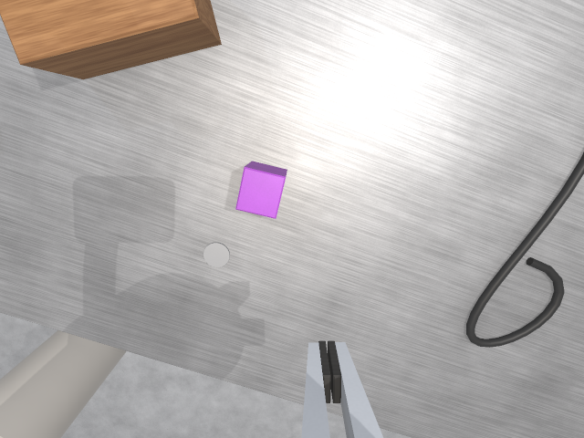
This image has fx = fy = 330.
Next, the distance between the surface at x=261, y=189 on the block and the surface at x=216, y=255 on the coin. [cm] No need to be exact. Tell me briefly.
The distance is about 8 cm.

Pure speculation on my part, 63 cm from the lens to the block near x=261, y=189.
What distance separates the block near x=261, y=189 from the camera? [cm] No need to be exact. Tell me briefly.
The block near x=261, y=189 sits about 21 cm away.

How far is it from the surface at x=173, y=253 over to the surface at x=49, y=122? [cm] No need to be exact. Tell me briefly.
That's roughly 13 cm.

